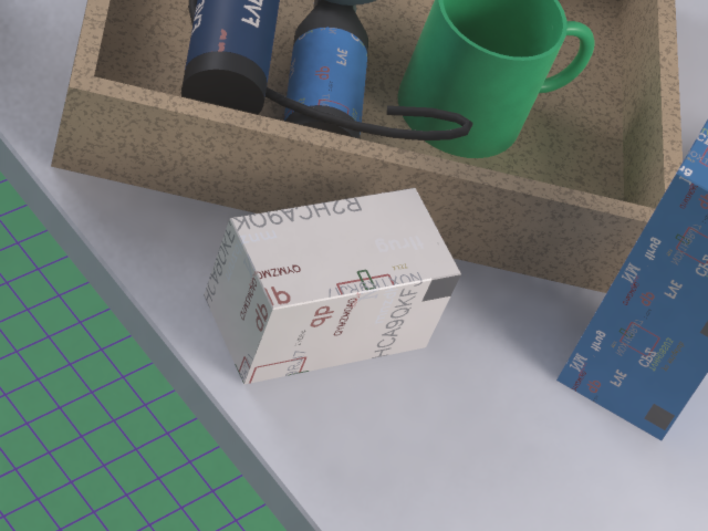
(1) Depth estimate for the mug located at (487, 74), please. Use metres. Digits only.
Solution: 1.36
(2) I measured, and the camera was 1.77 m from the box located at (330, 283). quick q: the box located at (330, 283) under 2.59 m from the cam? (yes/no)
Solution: yes
